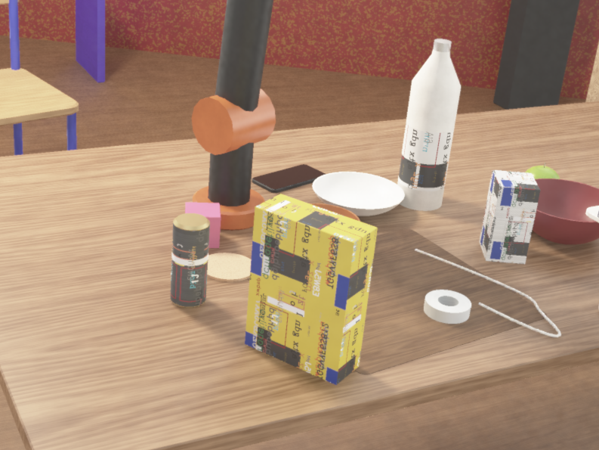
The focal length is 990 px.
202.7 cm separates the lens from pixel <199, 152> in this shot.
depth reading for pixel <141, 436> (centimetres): 117.9
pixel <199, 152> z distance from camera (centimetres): 202.7
